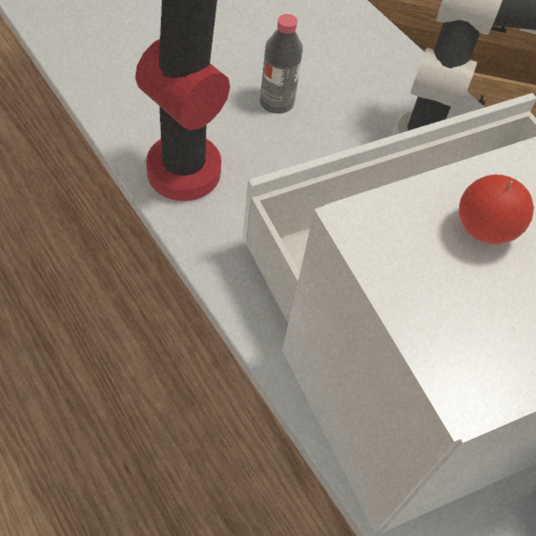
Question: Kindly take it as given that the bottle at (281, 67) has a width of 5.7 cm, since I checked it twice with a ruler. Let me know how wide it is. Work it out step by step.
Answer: Real size: about 5.7 cm (from the question)
There's nothing to calculate: the width is 5.7 cm.
